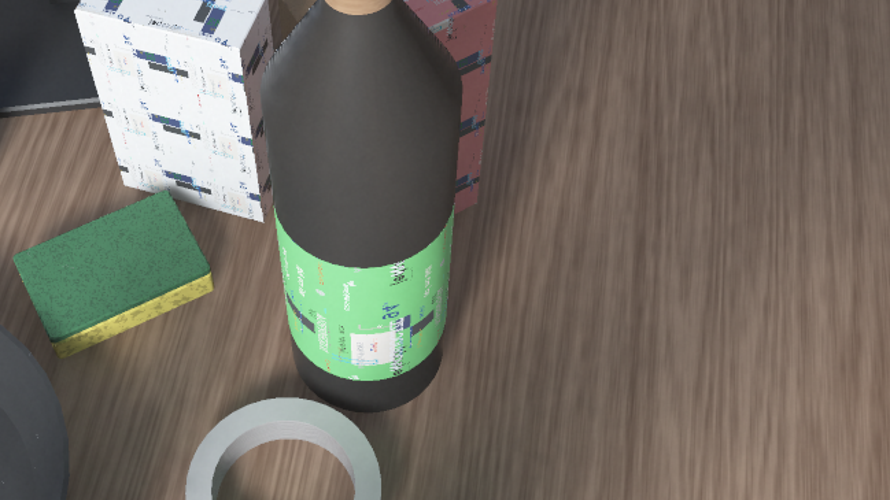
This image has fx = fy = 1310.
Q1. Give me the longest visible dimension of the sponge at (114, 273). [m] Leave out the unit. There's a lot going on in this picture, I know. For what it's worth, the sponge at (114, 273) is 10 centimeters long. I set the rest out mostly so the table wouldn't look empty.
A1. 0.1

